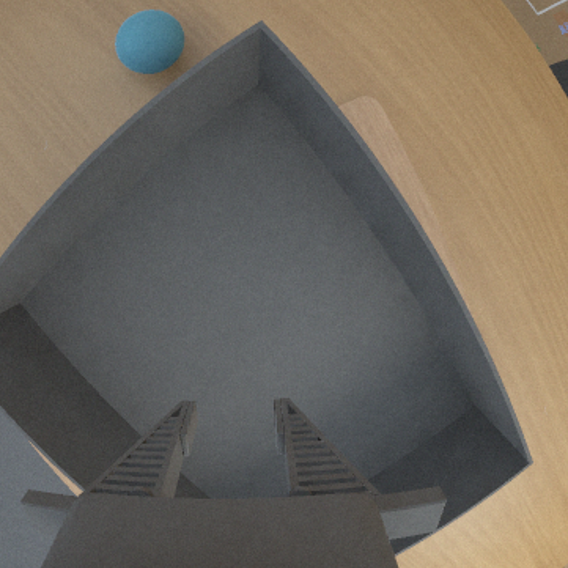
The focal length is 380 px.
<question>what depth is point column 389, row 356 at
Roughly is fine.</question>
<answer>Approx. 26 centimetres</answer>
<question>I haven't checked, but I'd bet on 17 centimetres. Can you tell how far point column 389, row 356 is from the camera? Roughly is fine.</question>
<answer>Approx. 26 centimetres</answer>
